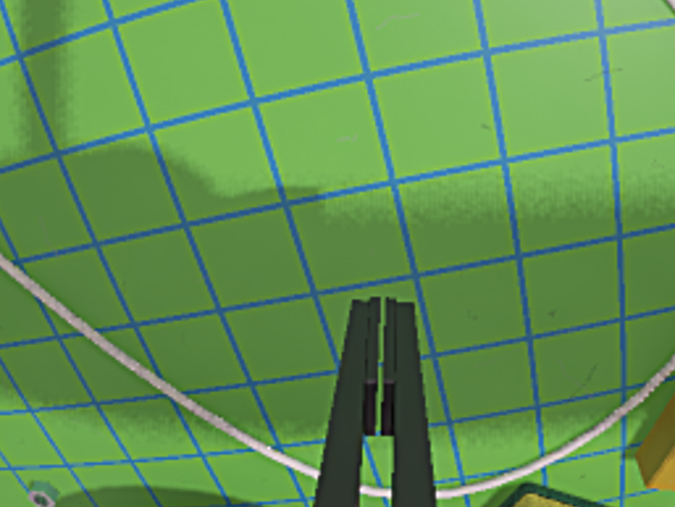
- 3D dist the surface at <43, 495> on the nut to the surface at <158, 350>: 11.5 cm.
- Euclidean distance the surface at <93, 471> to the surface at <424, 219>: 19.1 cm.
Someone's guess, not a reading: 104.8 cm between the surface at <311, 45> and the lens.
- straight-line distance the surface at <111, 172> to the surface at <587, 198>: 15.1 cm.
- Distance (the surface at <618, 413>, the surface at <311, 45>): 17.8 cm.
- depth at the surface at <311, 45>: 18.9 cm.
